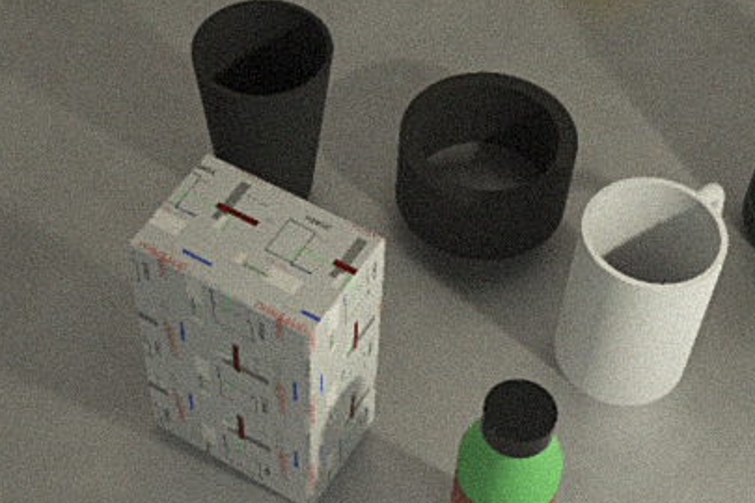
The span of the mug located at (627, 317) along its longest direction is 11.3 cm.
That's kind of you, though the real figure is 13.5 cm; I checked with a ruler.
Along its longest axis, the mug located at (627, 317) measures 13.5 cm.
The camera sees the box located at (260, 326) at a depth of 72.1 cm.
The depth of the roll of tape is 99.1 cm.
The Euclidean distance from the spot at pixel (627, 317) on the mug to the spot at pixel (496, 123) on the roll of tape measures 22.2 cm.
